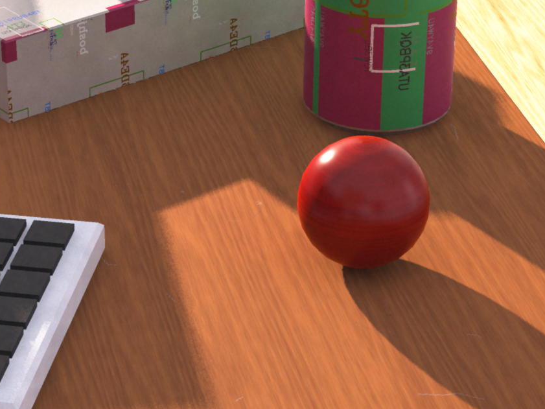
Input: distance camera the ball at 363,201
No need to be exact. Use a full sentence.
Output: The z-distance from the camera to the ball at 363,201 is 77 cm.
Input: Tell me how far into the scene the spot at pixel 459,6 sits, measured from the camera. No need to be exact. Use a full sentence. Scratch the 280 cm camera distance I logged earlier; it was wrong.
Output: The camera sees the spot at pixel 459,6 at a depth of 307 cm.
